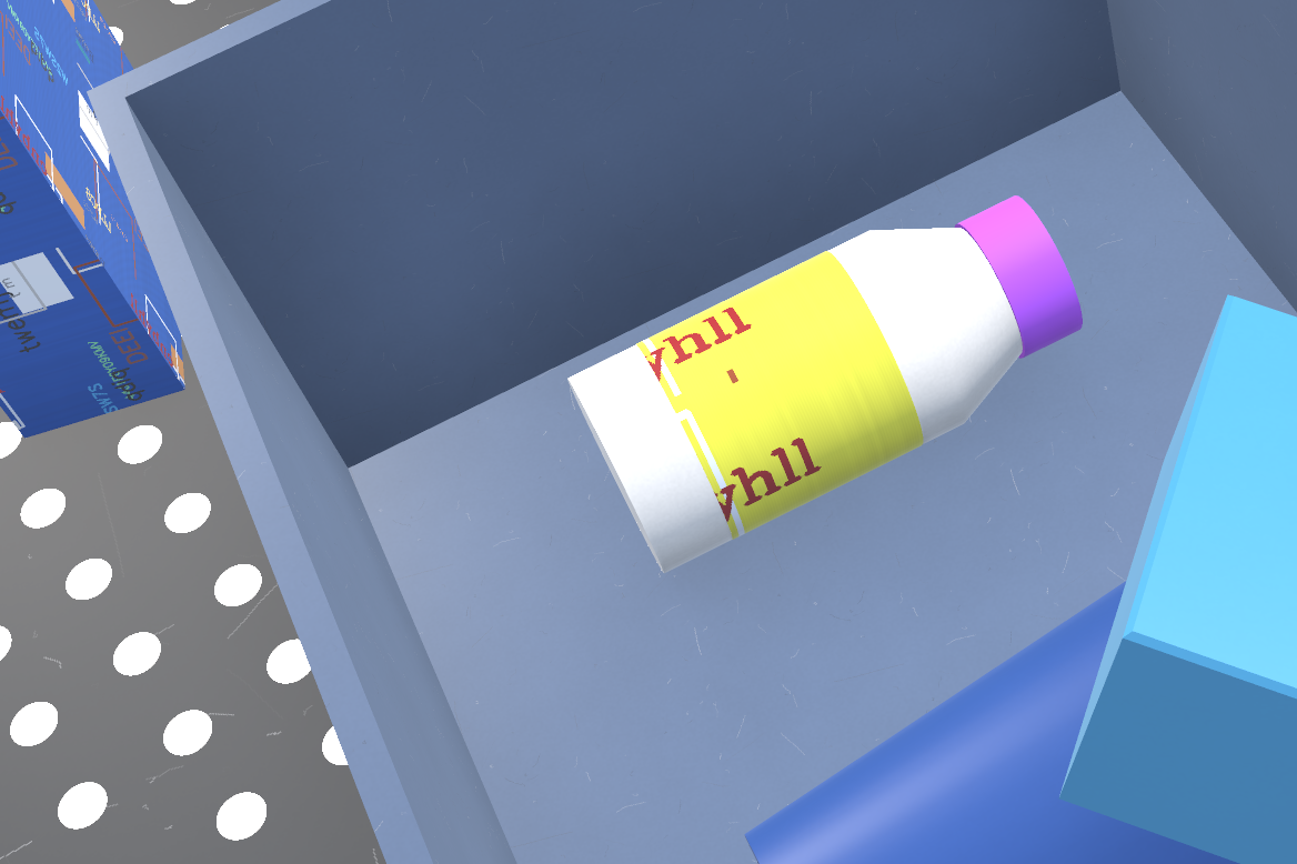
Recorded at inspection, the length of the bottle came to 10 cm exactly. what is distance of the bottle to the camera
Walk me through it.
Real span = 10.0 cm, as given
Edge pixels: (613, 477), (1060, 255)
Apparent span = √((1060 - 613)² + (477 - 255)²) = 499 px
Focal length ≈ 2580 px
Distance = focal length × real span / apparent span = 2580 × 10.0 / 499 = 51.7 cm
